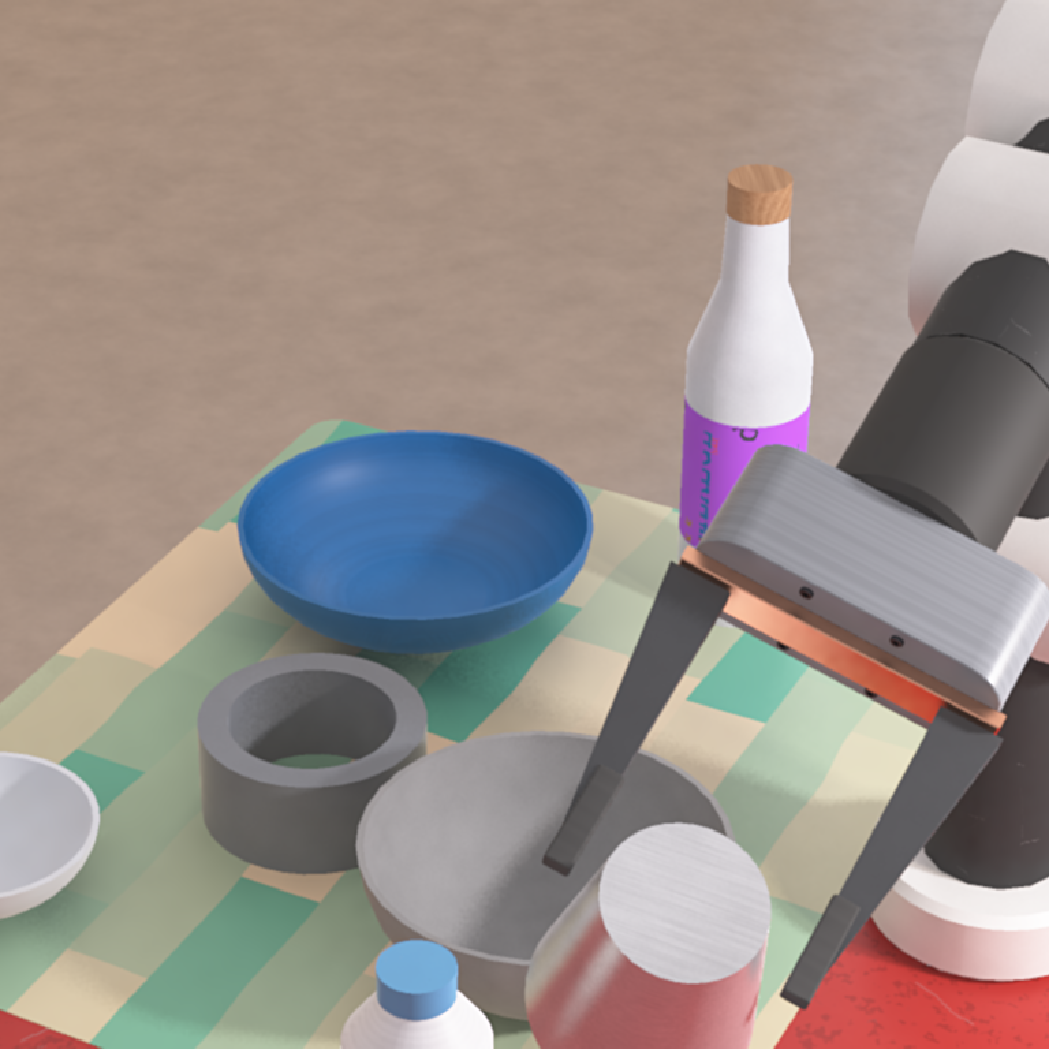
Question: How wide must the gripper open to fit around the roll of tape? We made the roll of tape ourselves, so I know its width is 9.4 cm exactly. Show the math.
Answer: Actual span ≈ 9.4 cm (from the question)
So the width is 9.4 cm.
